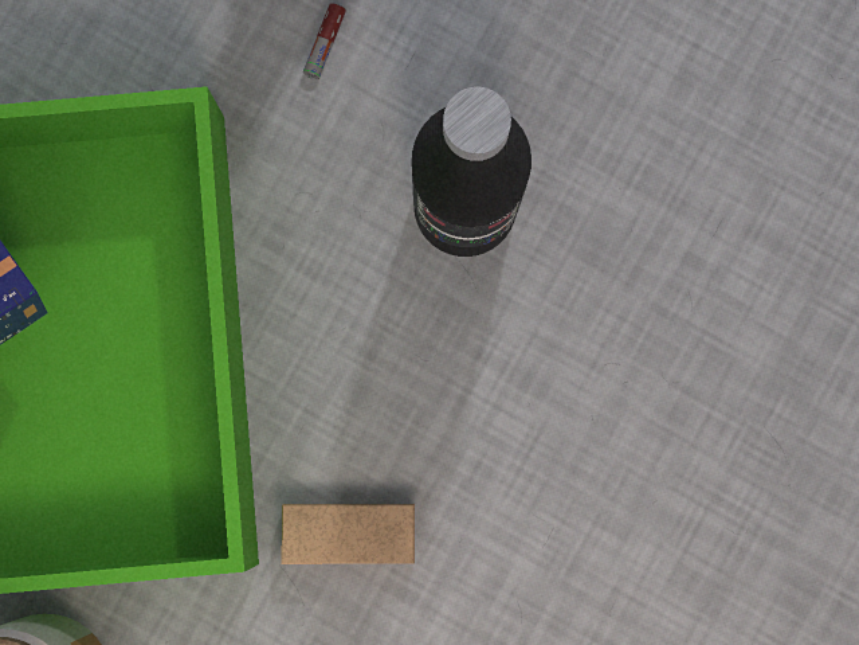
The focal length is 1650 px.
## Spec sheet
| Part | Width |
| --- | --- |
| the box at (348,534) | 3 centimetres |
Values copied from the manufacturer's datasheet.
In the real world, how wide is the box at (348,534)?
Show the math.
Physical size = 3.0 cm, as given
So the width is 3.0 cm.
